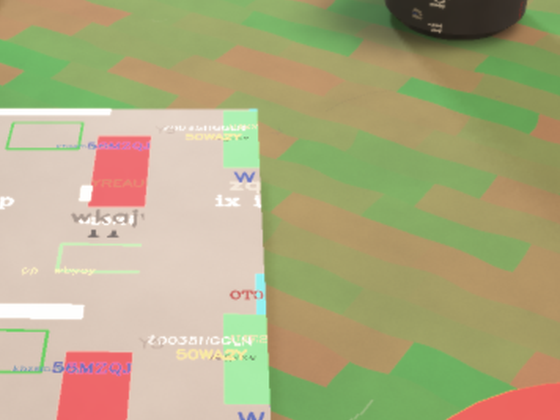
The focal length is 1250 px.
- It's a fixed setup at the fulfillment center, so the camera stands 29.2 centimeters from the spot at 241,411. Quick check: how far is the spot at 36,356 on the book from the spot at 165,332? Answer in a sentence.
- I get 3.3 centimeters.
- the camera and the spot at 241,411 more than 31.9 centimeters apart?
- No.
